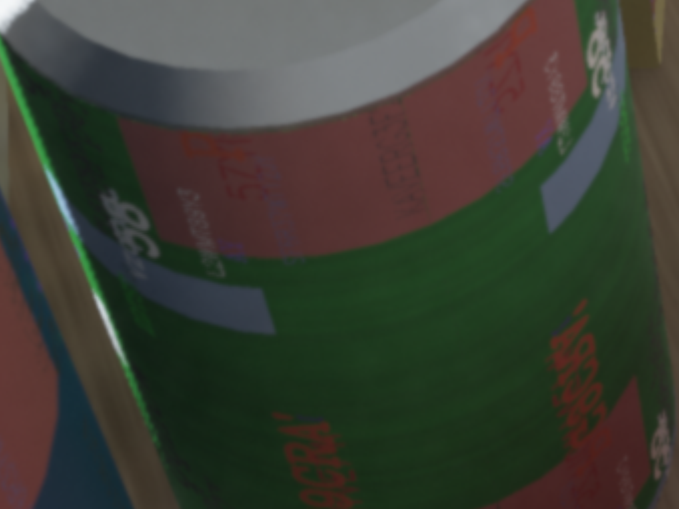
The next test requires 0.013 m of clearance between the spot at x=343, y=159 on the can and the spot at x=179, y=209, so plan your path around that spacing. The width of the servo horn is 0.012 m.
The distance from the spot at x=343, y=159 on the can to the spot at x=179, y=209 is 0.02 m.
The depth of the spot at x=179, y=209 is 0.347 m.
